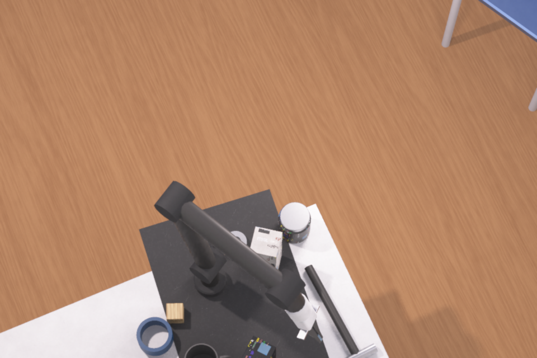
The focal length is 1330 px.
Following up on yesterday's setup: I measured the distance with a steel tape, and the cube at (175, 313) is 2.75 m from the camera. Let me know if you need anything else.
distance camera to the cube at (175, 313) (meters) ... 2.75
